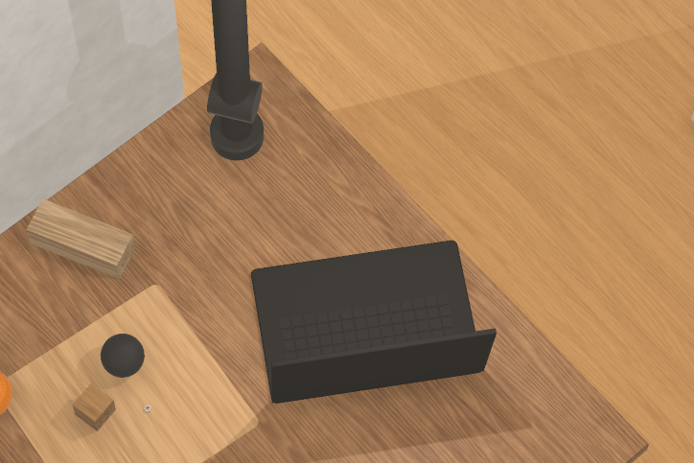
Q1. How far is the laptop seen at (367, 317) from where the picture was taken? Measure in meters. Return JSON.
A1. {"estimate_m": 3.34}

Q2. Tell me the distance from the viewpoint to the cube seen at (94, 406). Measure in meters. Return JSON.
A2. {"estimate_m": 3.24}

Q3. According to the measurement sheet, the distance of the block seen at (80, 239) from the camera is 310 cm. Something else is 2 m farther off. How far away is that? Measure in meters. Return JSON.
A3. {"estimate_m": 5.1}

